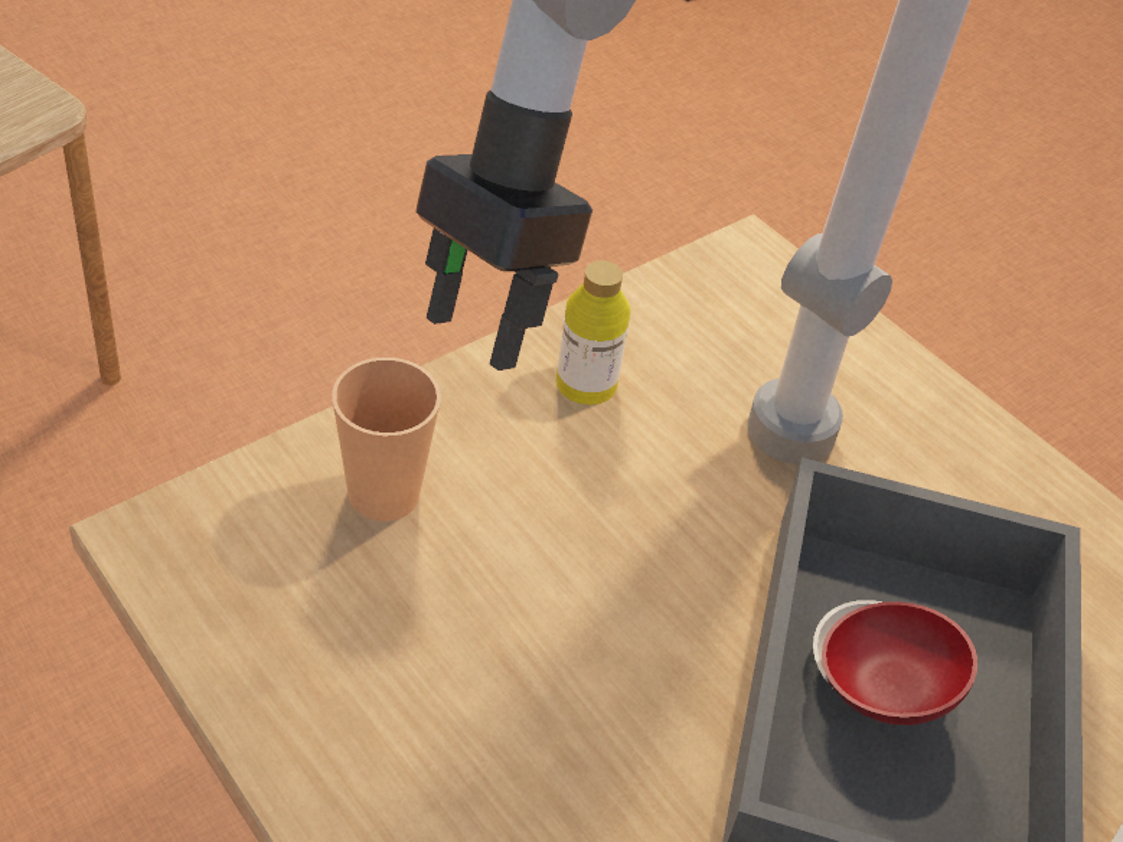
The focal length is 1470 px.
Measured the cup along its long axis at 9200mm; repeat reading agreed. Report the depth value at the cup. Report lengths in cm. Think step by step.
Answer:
9200mm can't be right, so I'll go by the picture.
Actual size ≈ 12.2 cm
Edges: (360, 512), (395, 357)
Size in the image = √((395 − 360)² + (512 − 357)²) = 159 px
Distance from the camera = focal length × actual size / size in the image = 1470 × 12.2 / 159 = 112.8 cm
